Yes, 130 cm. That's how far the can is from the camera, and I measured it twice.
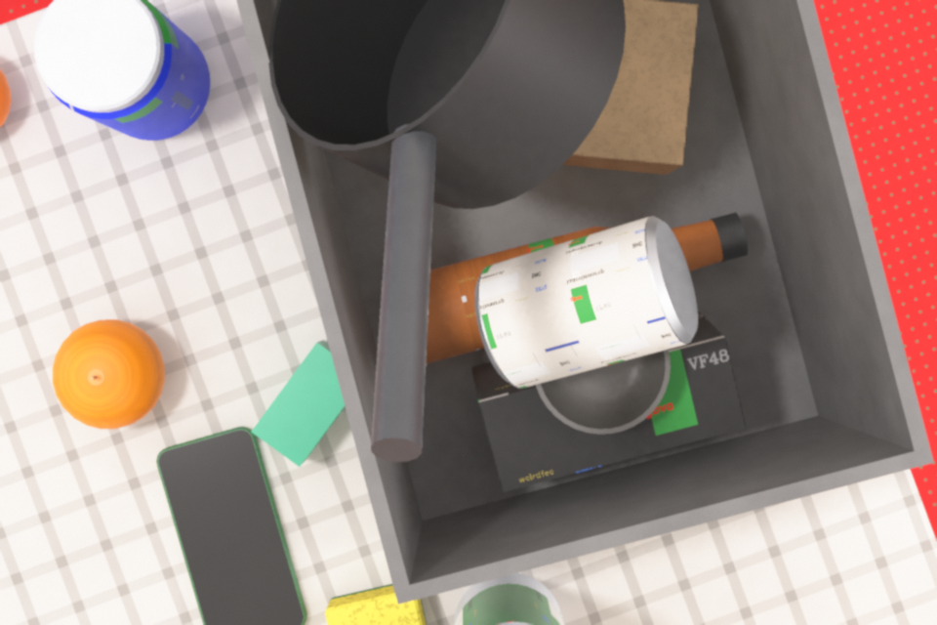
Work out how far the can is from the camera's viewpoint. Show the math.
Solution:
Distance ~ 130.0 cm (from the question)
No estimate is needed, so the answer is 130.0 cm.
